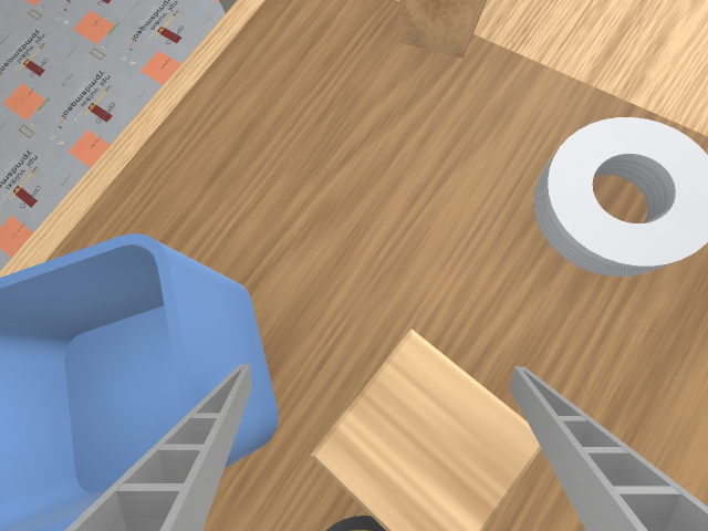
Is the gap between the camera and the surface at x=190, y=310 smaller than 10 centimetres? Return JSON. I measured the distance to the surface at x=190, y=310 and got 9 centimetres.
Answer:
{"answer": true}
